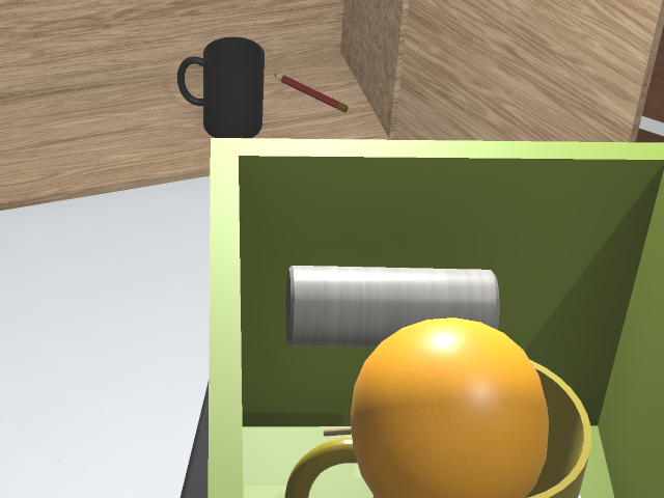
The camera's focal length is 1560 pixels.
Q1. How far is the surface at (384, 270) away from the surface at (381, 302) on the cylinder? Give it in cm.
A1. 1.6 cm

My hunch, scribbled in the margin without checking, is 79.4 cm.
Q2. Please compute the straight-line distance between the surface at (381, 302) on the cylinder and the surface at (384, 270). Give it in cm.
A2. 1.6 cm

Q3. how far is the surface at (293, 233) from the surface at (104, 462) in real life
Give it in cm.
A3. 105.5 cm

